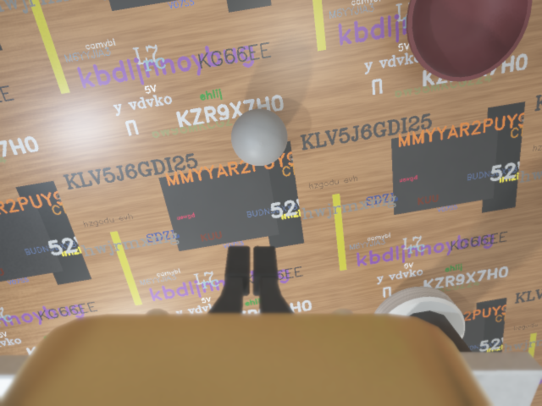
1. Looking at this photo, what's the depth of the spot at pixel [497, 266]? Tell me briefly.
The camera is 14.8 inches from the spot at pixel [497, 266].
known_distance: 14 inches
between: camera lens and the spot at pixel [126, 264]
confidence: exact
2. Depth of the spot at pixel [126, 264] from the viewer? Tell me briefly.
Depth: 14 inches.
